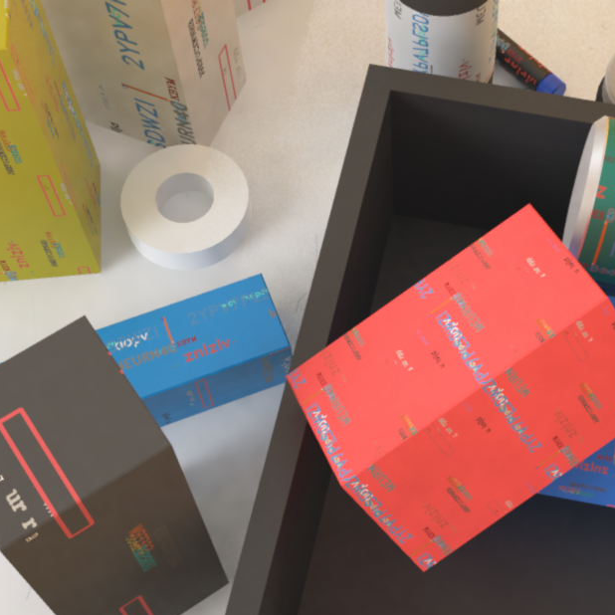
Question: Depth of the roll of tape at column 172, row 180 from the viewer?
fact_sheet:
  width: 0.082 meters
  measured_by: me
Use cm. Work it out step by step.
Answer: Actual span ≈ 8.2 cm (your figure)
Edge pixels: (126, 227), (247, 187)
Apparent span = sqrt((247 - 126)^2 + (227 - 187)^2) = 127 px
Focal length ≈ 1420 px
Distance = focal length * actual span / apparent span = 1420 * 8.2 / 127 = 91.7 cm
